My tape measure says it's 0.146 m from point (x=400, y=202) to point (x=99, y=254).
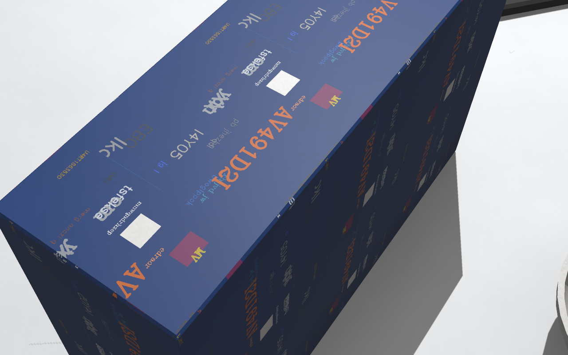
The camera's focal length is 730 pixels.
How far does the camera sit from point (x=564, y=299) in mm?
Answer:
264
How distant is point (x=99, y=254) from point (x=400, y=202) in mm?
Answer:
146
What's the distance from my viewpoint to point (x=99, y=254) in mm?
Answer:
152
